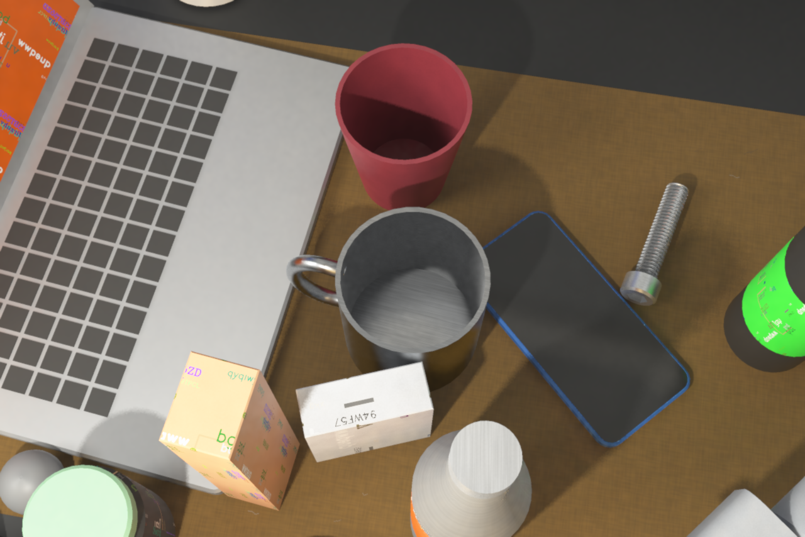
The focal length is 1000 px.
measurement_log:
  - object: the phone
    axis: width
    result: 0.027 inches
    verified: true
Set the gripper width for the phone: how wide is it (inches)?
It looks closer to 3 inches, so I'd double-check that 0.027 inches.
